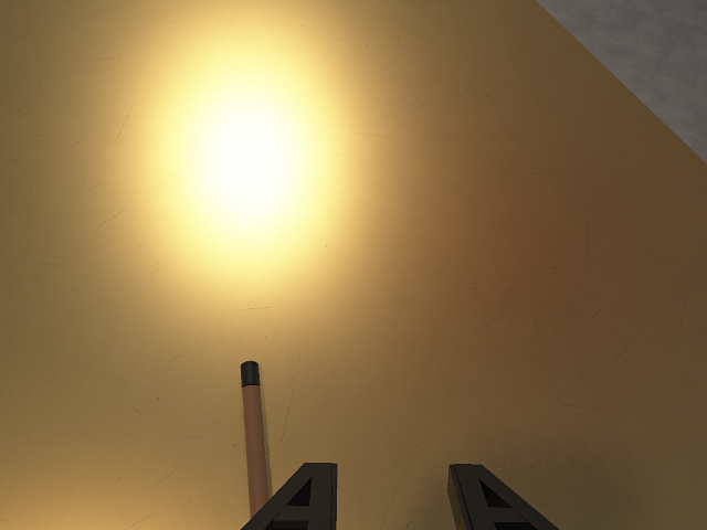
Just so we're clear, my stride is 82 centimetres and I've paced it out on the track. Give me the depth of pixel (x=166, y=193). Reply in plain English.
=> Relative to the camera, pixel (x=166, y=193) sits at a depth of 36.7 centimetres.
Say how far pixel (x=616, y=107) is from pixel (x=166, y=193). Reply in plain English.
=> The direct distance between pixel (x=616, y=107) and pixel (x=166, y=193) works out to 31.5 centimetres.
